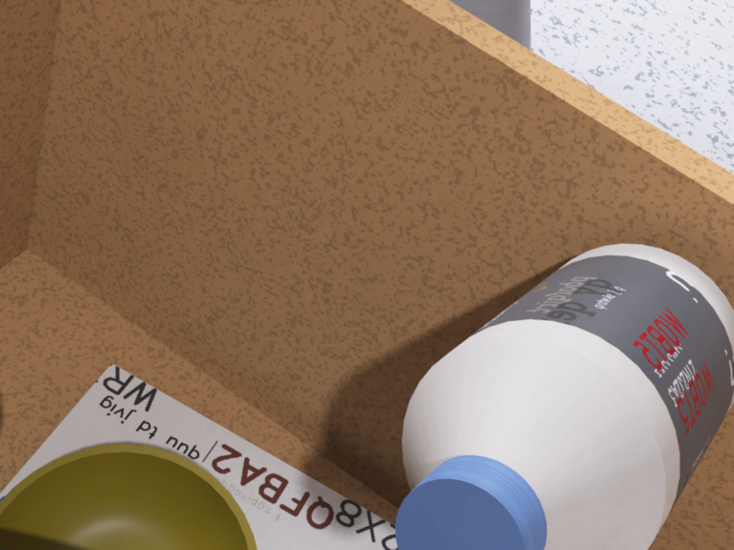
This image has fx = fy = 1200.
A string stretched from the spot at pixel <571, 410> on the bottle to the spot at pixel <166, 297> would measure 278mm.
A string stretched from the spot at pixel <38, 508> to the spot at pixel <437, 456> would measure 204mm.
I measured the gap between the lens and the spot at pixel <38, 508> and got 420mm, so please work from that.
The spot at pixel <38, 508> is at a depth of 420mm.
